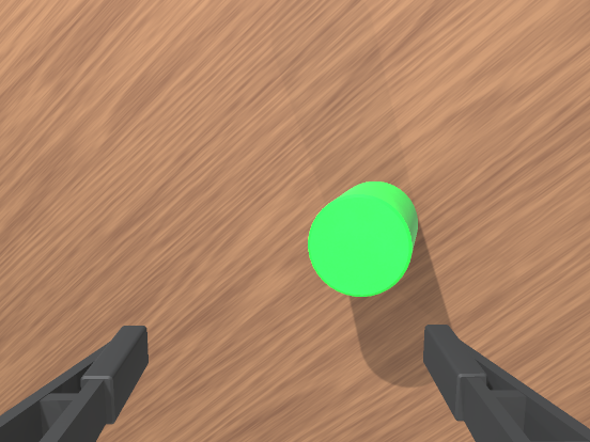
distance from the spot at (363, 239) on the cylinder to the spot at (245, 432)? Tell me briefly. 15.5 centimetres or so.
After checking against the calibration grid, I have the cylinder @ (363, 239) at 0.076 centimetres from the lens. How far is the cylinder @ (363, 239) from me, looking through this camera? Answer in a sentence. It looks closer to 23.7 centimetres, so I'd double-check that 0.076 centimetres.
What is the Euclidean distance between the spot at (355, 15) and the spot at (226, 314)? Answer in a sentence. The distance is about 16.5 centimetres.
